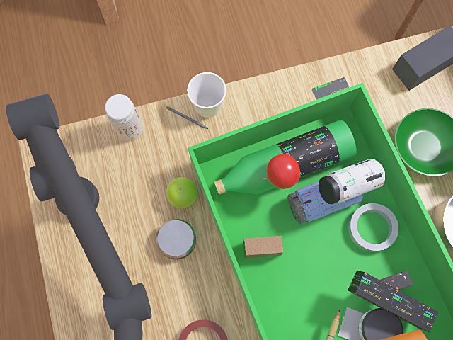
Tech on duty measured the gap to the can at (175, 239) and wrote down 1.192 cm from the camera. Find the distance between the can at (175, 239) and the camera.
That 1.192 cm doesn't fit this picture. I'd estimate 1.192 meters.
